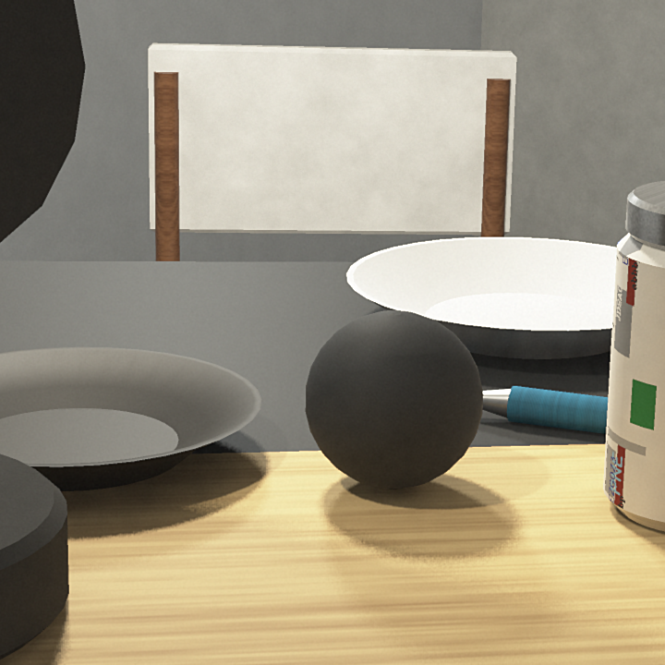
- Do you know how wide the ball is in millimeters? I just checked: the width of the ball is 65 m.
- Roughly 65mm. The 65 m figure must have the wrong number or unit.
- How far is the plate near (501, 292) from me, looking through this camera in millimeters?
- 1010mm
